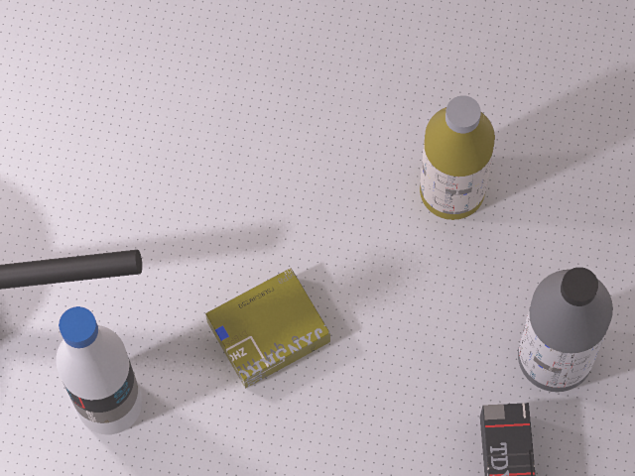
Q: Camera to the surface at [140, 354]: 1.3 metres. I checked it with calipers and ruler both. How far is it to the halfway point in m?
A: 0.65 m
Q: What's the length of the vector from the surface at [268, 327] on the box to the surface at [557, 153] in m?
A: 0.24 m
